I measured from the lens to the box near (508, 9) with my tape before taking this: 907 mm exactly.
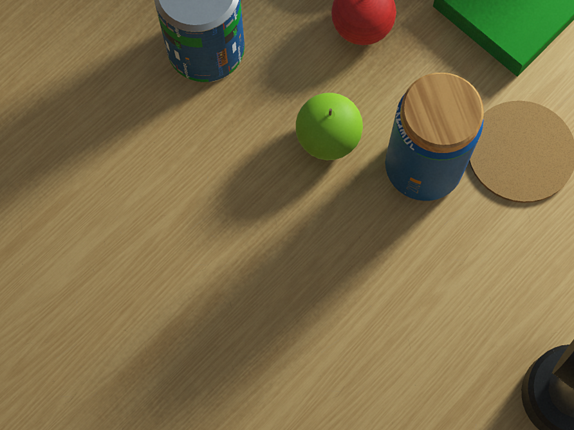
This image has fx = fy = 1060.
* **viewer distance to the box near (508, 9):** 907 mm
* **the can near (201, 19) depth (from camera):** 818 mm
